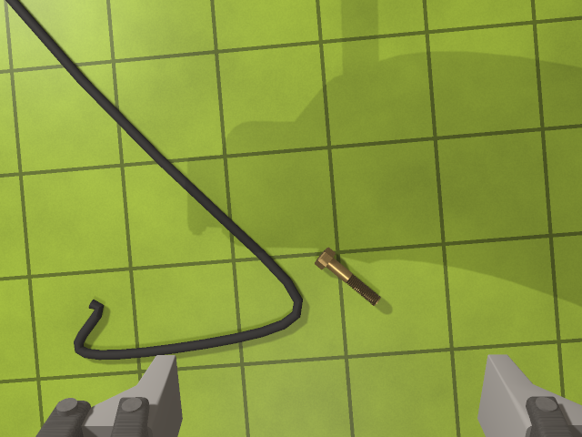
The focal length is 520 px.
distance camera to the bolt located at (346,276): 0.25 m
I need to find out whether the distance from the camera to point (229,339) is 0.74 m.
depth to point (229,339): 0.25 m
